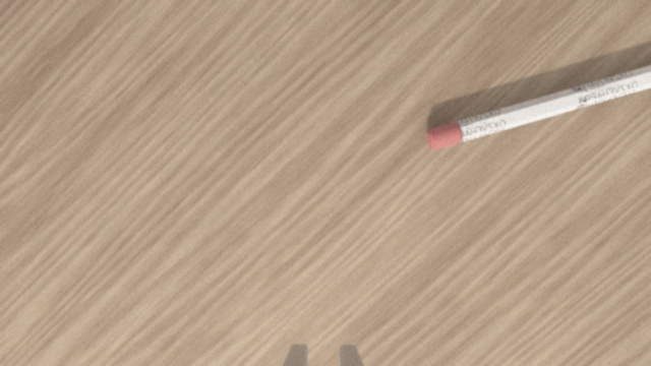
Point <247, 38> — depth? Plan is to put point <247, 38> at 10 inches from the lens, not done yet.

7 inches

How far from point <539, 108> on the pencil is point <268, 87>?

4 inches

